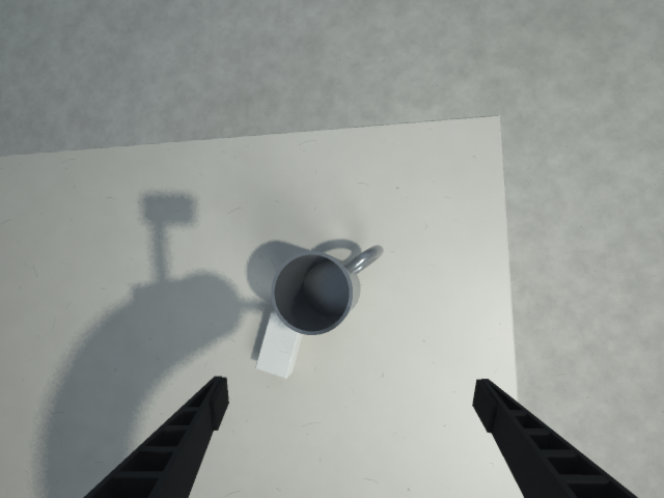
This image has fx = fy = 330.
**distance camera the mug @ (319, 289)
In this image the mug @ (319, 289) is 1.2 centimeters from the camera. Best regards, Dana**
Roughly 37.1 centimeters. The 1.2 centimeters figure must have the wrong number or unit.

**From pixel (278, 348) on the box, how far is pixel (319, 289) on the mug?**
7.5 centimeters

